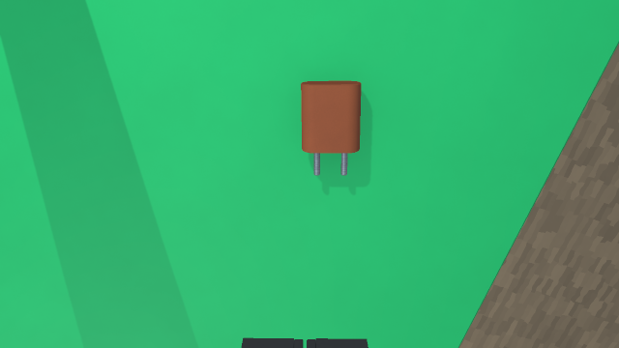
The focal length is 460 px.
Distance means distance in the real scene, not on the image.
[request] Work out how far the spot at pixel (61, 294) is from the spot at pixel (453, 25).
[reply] 36 centimeters
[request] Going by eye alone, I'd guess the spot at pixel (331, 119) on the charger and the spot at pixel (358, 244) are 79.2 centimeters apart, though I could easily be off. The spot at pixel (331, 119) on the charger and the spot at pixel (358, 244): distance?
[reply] 10.4 centimeters
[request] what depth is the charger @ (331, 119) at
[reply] 30.3 centimeters
